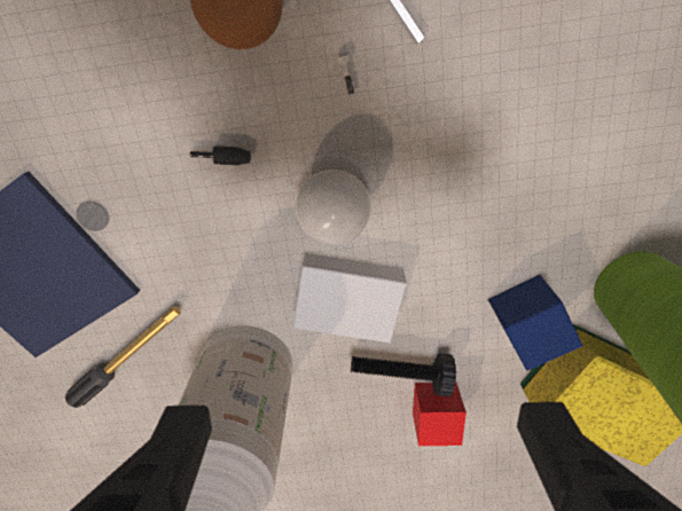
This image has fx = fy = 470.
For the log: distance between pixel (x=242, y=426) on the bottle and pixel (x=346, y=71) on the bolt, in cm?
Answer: 19.6 cm
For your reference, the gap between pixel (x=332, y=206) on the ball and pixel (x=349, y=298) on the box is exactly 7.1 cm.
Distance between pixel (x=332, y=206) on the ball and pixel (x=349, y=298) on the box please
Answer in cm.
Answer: 7.1 cm
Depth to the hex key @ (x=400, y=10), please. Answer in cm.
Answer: 23.5 cm
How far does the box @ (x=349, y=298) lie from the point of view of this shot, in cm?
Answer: 29 cm
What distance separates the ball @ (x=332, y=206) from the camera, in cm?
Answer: 24.2 cm
